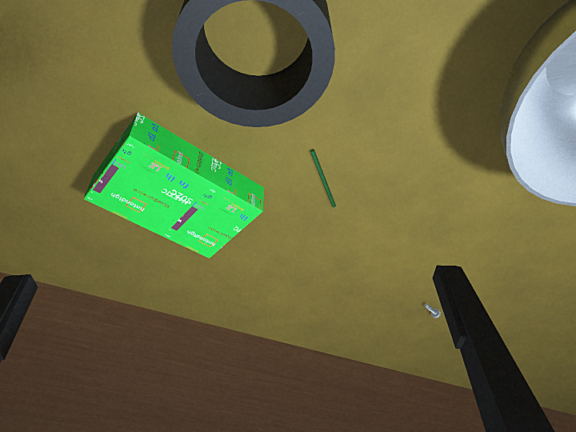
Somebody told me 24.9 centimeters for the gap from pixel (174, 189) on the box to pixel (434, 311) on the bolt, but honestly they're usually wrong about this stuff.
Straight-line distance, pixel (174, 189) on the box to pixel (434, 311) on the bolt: 37.5 centimeters.
